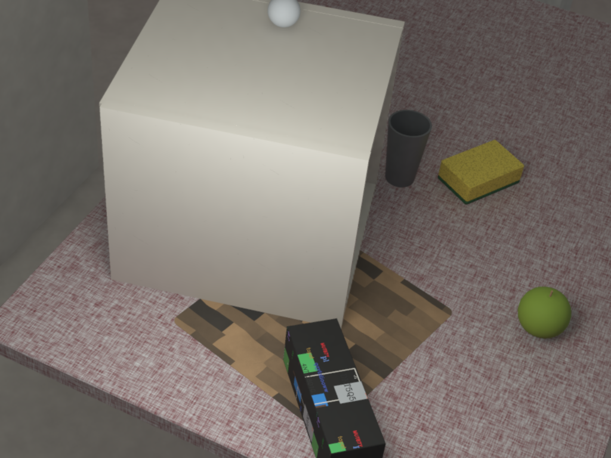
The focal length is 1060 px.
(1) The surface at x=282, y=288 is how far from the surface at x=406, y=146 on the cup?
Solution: 0.32 metres
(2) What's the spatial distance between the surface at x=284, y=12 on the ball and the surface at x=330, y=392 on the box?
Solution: 0.49 metres
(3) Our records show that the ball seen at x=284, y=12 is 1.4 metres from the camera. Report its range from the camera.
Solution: 1.4 metres
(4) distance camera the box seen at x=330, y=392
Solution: 1.29 metres
